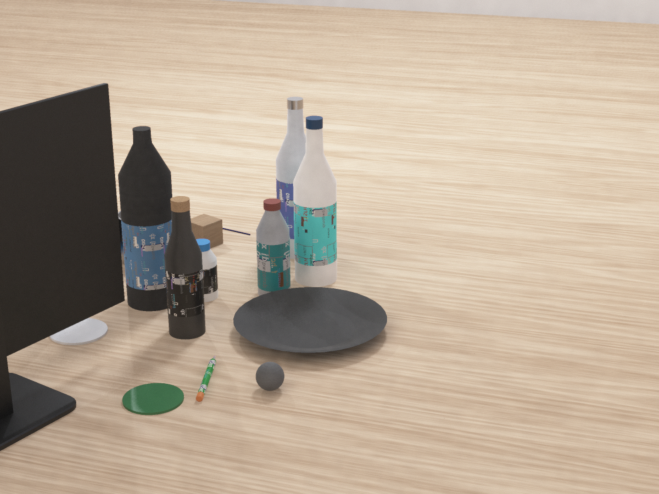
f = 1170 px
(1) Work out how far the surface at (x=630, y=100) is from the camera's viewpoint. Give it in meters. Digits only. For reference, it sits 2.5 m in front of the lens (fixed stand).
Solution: 2.5
